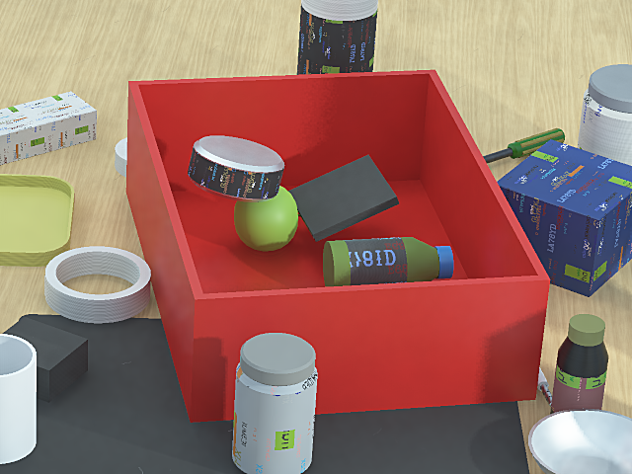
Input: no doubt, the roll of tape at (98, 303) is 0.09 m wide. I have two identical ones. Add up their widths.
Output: 0.18 m.
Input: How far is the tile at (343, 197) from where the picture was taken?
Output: 2.22 m.
